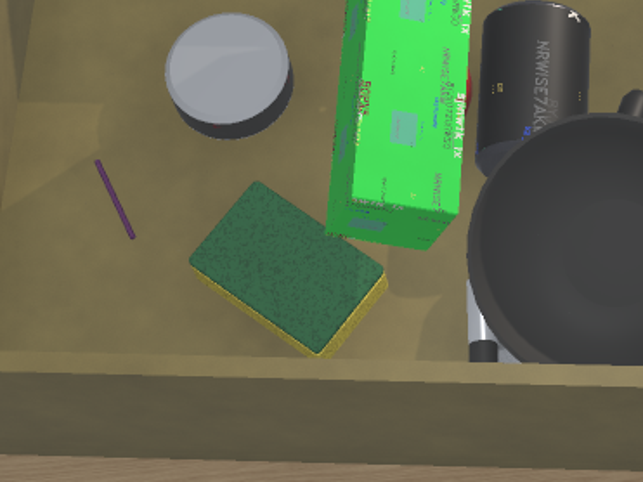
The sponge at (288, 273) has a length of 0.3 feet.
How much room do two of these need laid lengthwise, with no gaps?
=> 0.6 feet.
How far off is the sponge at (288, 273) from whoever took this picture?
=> About 3.8 feet.
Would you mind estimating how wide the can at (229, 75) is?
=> About 0.2 feet.
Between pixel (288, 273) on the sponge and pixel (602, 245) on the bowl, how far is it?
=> About 0.6 feet.
